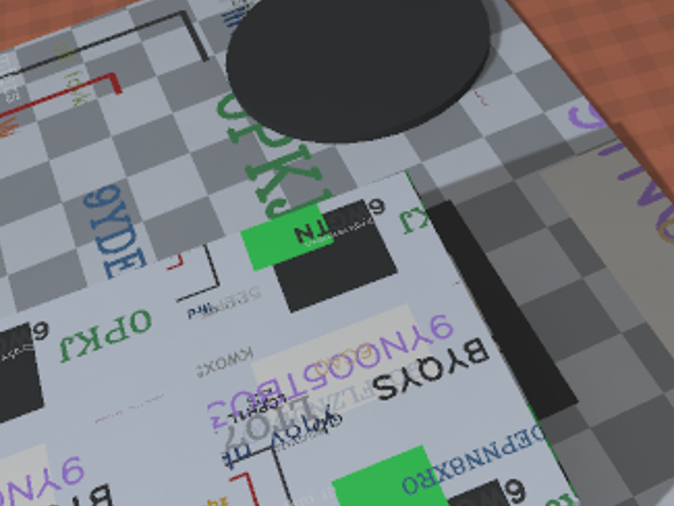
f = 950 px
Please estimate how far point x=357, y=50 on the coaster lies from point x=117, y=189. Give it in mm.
105
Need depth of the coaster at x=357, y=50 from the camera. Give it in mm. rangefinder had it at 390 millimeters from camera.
390
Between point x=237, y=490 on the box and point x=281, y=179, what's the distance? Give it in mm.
165
